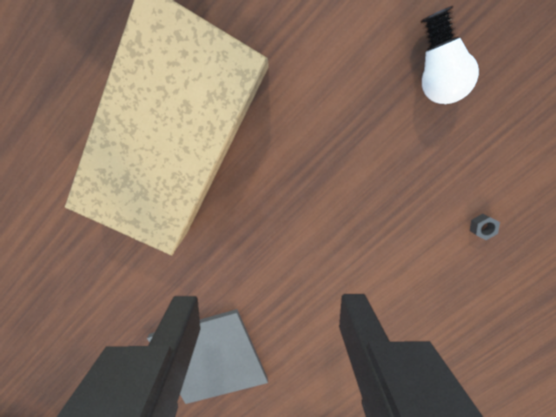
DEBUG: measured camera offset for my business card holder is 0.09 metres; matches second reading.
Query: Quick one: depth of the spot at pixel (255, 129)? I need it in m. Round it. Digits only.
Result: 0.16
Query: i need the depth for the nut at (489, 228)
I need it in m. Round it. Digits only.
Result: 0.18
